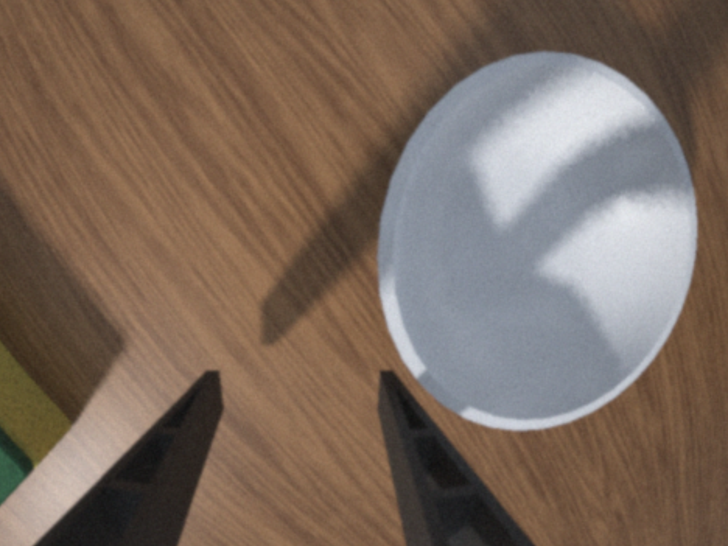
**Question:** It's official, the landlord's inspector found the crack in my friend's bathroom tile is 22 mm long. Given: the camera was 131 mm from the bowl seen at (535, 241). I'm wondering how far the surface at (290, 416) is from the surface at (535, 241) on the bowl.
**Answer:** 104 mm

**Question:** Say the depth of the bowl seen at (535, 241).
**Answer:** 131 mm

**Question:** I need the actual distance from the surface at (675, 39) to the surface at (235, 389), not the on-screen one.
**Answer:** 225 mm

